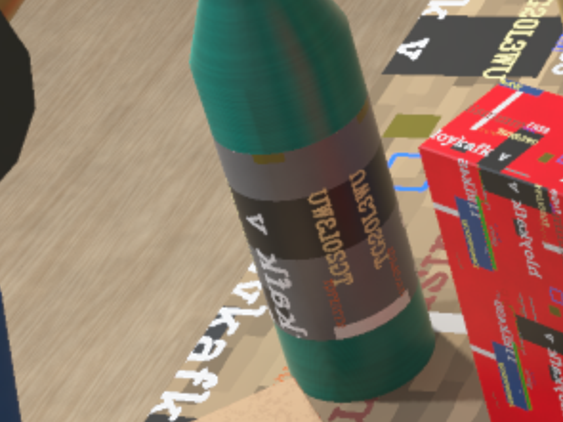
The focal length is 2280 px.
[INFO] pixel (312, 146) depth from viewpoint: 104 centimeters
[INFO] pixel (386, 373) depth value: 111.5 centimeters
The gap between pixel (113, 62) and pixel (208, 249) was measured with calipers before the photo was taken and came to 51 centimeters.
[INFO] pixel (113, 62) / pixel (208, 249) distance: 51 centimeters
